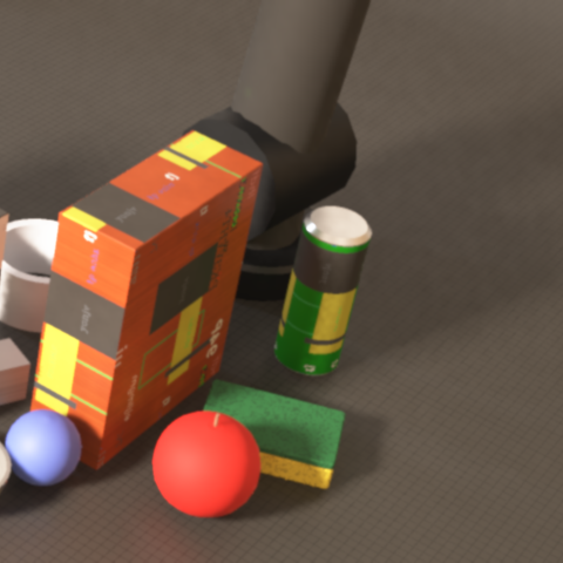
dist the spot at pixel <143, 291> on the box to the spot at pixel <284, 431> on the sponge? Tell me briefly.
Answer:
Around 0.6 feet.
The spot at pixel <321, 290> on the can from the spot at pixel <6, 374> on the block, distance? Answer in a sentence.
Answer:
My estimate is 0.8 feet.
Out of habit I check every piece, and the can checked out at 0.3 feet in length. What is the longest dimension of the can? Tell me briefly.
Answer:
0.3 feet end to end.
